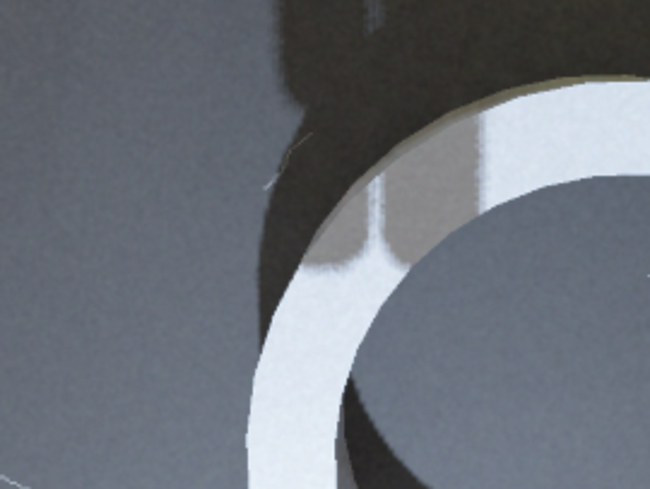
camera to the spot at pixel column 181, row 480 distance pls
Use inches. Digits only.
8.1

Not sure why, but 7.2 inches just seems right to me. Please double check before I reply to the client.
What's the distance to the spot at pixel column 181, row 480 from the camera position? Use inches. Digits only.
8.1

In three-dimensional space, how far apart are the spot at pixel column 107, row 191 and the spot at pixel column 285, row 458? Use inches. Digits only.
1.9

